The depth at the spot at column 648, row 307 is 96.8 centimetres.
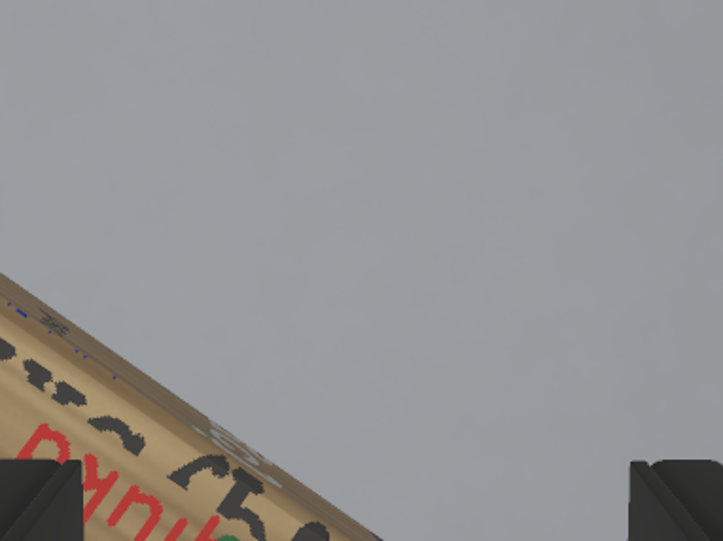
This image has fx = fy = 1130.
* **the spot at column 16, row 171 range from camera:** 87.9 centimetres
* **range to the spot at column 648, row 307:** 96.8 centimetres
